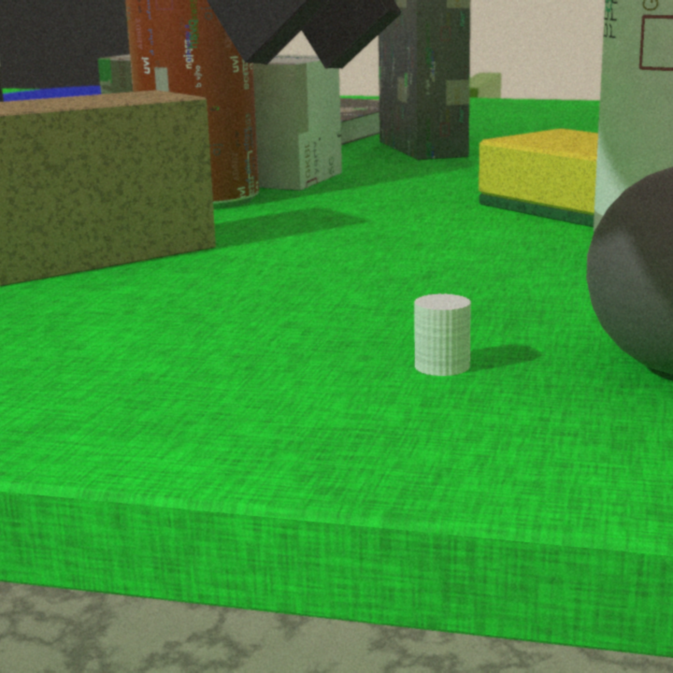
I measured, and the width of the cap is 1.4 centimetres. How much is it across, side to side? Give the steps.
True size = 1.4 cm (from the question)
No estimate is needed, so the answer is 1.4 cm.
